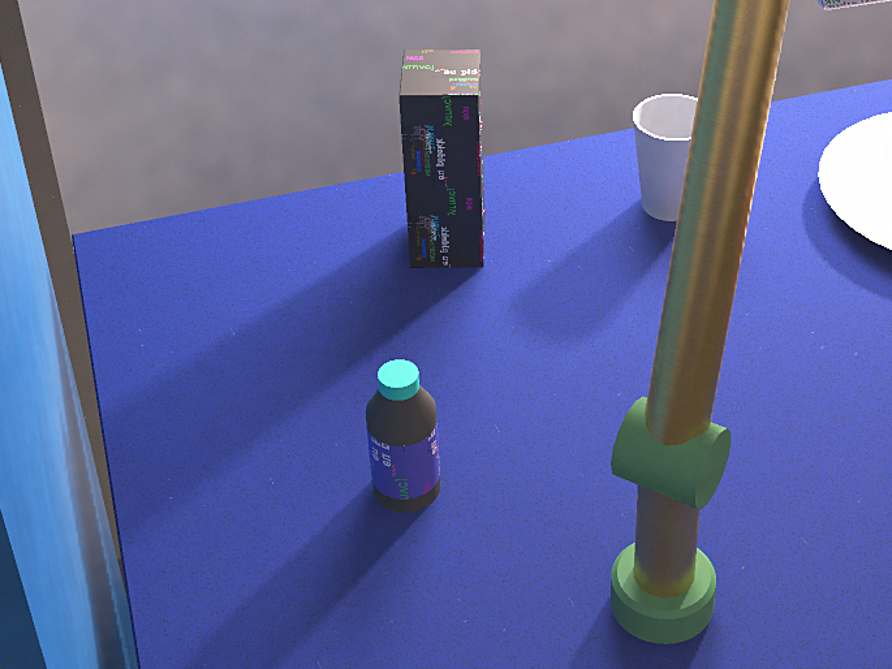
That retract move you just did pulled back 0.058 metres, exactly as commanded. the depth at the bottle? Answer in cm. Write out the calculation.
Physical size ≈ 5.2 cm
Endpoints: (367, 438), (437, 434)
Apparent size = sqrt((437 - 367)^2 + (438 - 434)^2) = 70 px
Focal length ≈ 1640 px
Depth = focal length * physical size / apparent size = 1640 * 5.2 / 70 = 121.8 cm
